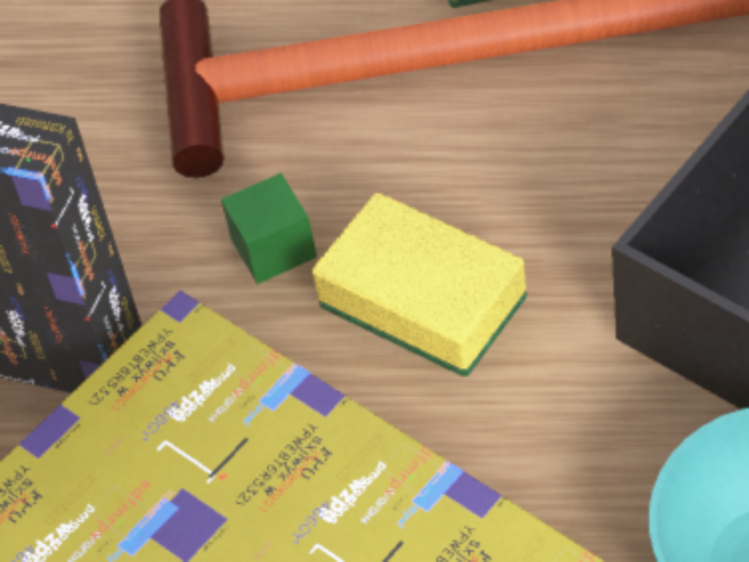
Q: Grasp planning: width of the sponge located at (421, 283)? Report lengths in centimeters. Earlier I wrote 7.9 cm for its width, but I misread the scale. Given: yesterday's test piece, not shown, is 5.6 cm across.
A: 6.4 cm
